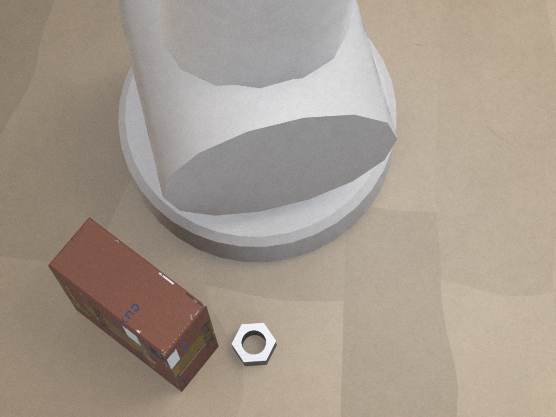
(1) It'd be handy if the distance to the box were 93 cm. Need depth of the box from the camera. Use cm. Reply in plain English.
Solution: 66.7 cm, roughly.
